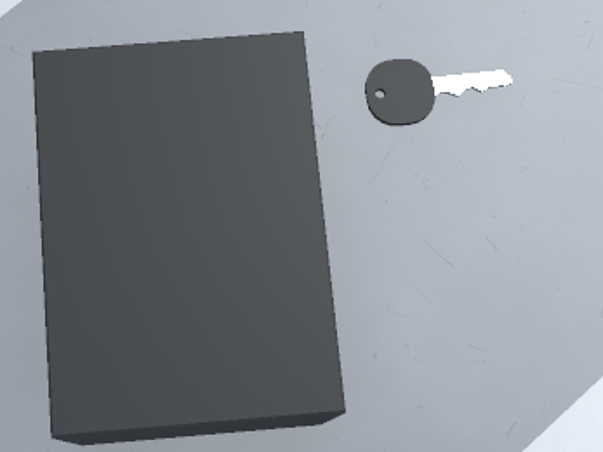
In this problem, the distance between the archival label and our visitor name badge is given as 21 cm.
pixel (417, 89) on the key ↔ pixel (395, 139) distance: 2.2 cm
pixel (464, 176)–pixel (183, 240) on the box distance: 13.8 cm
